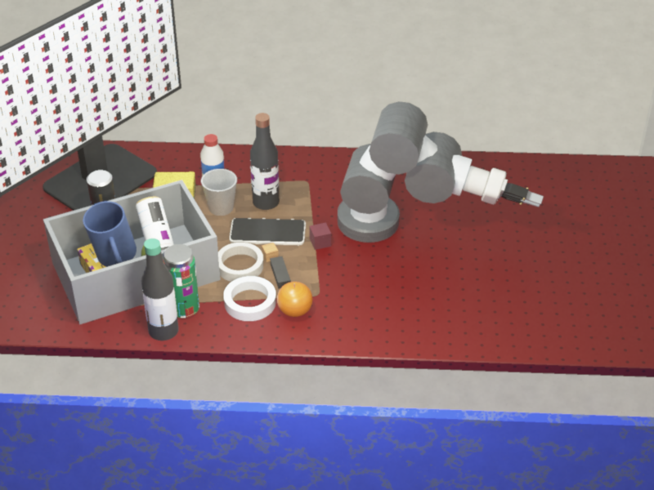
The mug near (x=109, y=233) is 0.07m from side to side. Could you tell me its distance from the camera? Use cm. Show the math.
Real span = 7.0 cm (as stated)
Edges: (90, 239), (128, 226)
Apparent span = sqrt((128 - 90)^2 + (239 - 226)^2) = 40 px
Focal length ≈ 1190 px
Distance from the camera = focal length * real span / apparent span = 1190 * 7.0 / 40 = 208.2 cm
